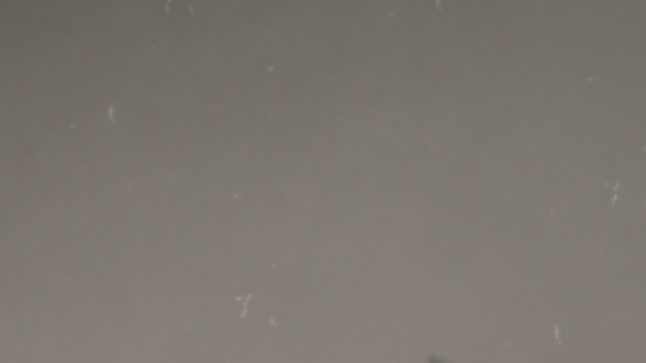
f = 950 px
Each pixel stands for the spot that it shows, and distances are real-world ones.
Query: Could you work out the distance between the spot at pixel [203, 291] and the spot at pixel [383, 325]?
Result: roughly 9.1 cm
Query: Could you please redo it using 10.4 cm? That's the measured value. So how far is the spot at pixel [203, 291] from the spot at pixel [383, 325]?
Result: According to the information above, 10.4 cm.
